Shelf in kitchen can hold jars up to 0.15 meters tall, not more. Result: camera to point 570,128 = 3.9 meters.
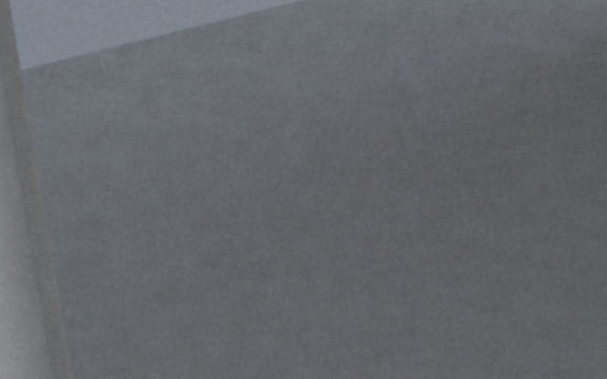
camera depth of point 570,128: 3.9 meters
